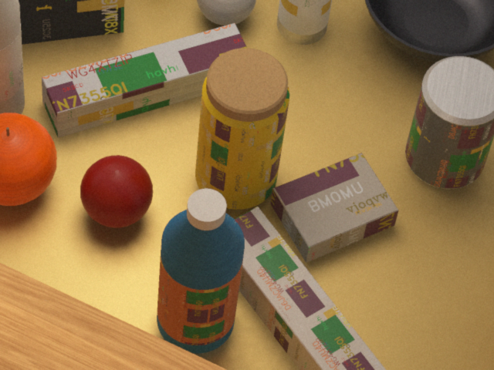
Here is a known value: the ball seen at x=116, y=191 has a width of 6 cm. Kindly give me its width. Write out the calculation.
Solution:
Physical size ≈ 6.0 cm, as given
Answer: 6.0 cm
